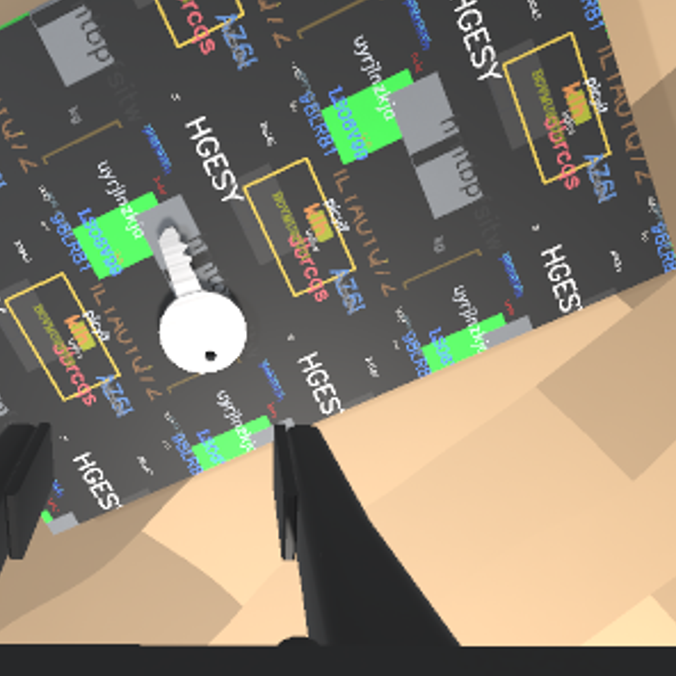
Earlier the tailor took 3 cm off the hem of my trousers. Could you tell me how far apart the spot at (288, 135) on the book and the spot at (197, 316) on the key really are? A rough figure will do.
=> 6 cm
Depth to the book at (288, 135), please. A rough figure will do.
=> 23 cm
